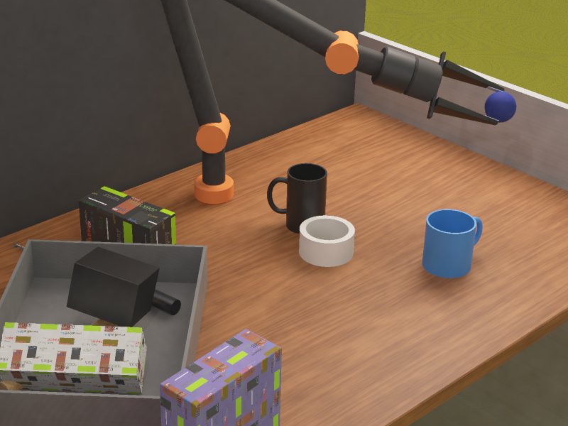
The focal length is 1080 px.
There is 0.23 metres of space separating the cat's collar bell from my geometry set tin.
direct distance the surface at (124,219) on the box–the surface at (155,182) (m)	0.31
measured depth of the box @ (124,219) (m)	1.84
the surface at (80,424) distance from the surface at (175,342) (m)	0.25
